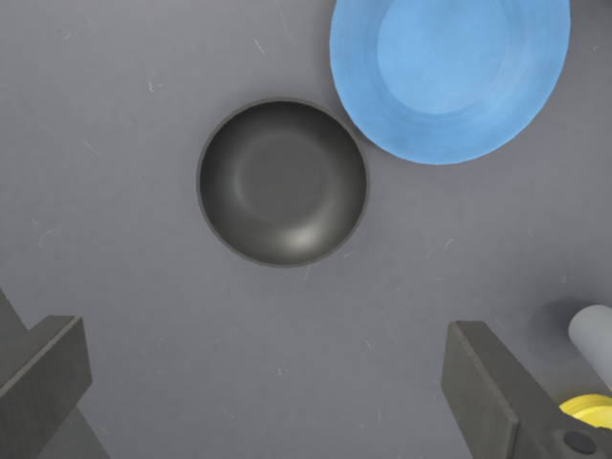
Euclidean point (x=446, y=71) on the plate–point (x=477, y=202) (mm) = 116
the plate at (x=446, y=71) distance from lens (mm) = 344
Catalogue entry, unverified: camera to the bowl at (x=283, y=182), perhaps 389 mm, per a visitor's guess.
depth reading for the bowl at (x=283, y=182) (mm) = 368
